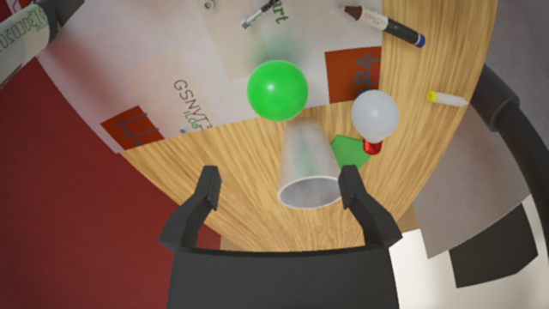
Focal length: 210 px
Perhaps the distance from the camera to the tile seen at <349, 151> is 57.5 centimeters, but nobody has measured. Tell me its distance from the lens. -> 29.3 centimeters
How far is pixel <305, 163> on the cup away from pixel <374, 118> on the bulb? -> 8.1 centimeters
